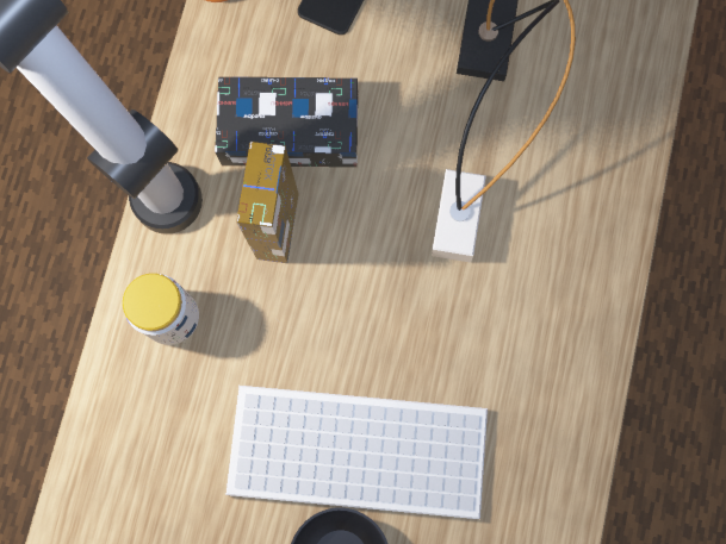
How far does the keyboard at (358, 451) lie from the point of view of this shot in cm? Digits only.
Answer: 120
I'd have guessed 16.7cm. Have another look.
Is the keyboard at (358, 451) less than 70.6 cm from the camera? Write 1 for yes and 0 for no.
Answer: 0
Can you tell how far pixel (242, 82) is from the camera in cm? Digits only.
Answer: 125.2
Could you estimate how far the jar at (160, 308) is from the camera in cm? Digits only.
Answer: 113.6
